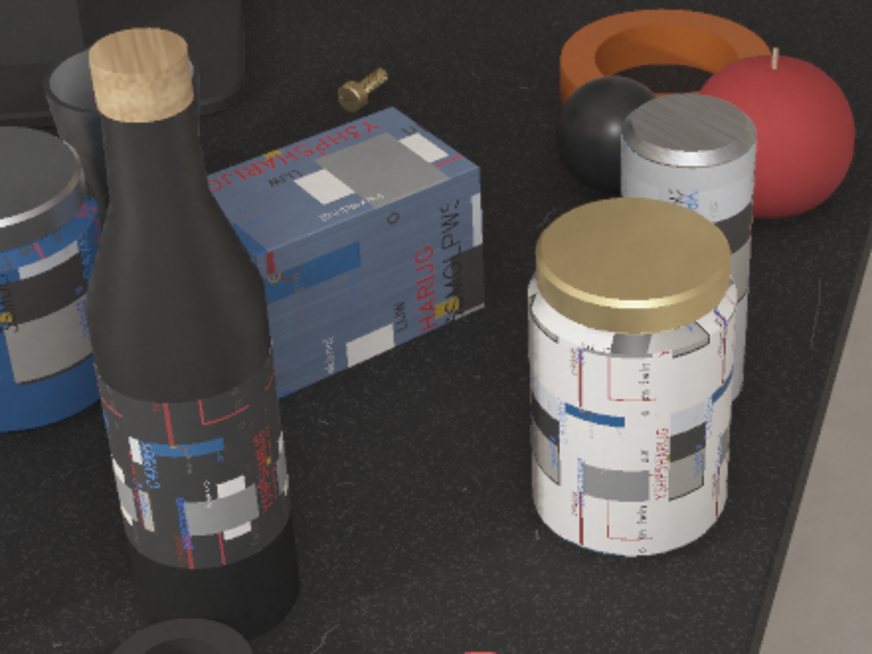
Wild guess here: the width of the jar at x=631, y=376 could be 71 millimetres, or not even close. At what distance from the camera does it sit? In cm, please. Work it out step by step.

Physical size: about 7.5 cm
Edge pixels: (530, 377), (732, 377)
Size in pixels = 732 - 530 = 202 px
Focal length: about 1990 px
Depth = focal length * physical size / size in pixels = 1990 * 7.5 / 202 = 73.9 cm
